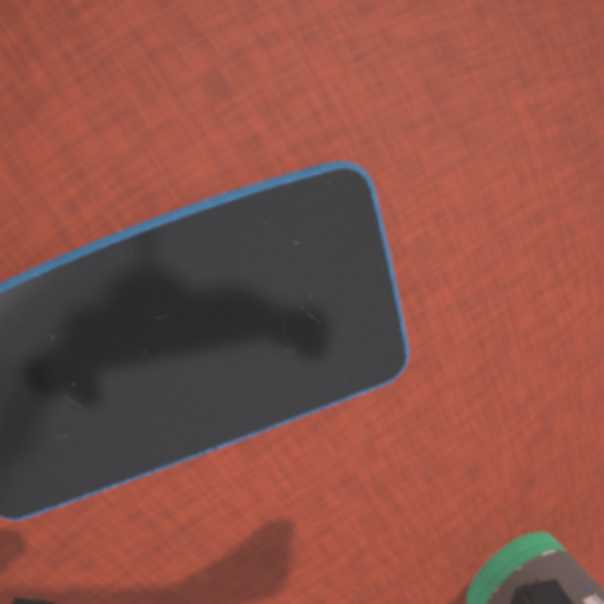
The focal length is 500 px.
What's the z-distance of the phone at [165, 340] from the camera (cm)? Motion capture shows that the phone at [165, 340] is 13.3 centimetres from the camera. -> 13.3
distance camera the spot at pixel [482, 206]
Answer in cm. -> 15.8
